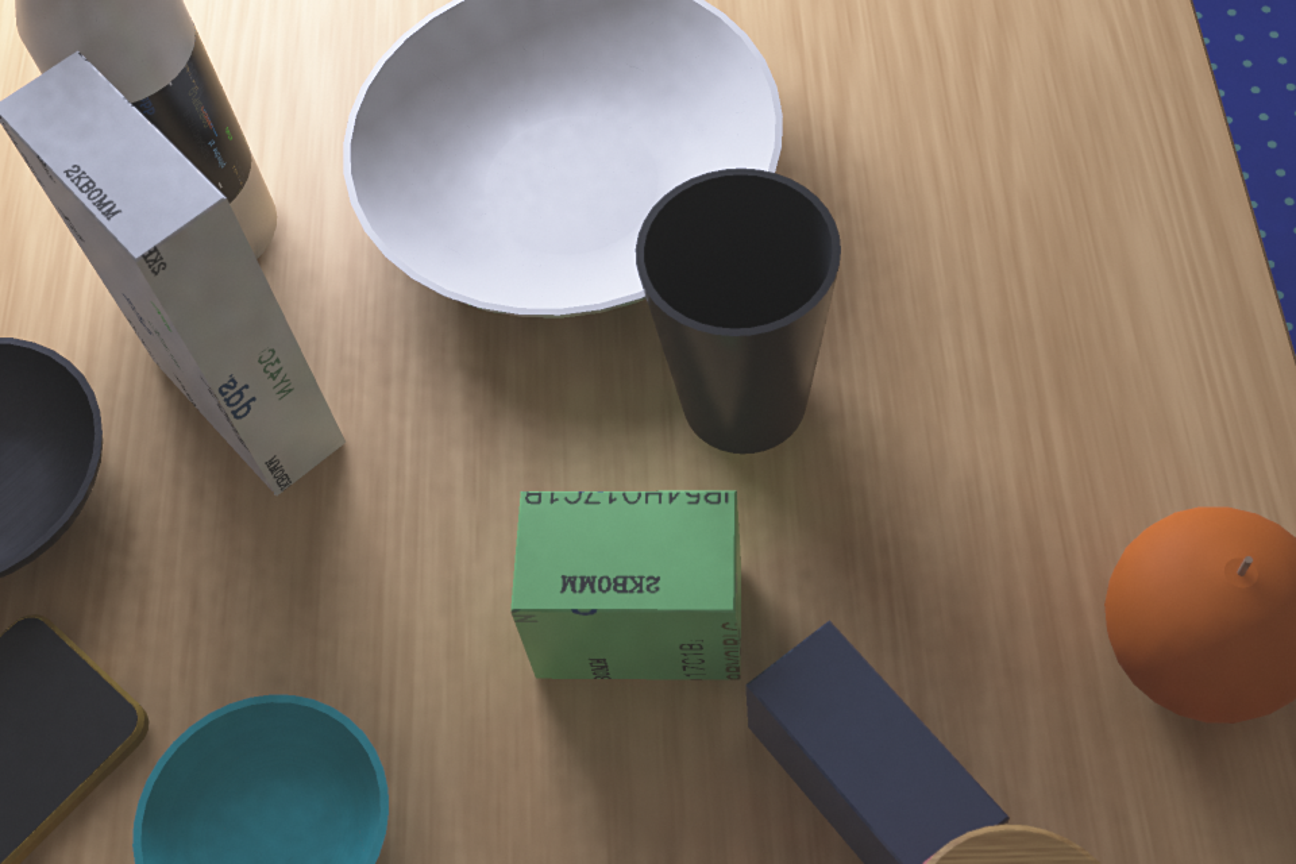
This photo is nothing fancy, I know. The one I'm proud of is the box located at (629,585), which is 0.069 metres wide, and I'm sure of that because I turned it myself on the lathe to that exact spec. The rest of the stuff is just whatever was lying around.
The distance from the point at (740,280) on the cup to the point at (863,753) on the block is 0.173 metres.
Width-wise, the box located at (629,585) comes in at 0.069 metres.
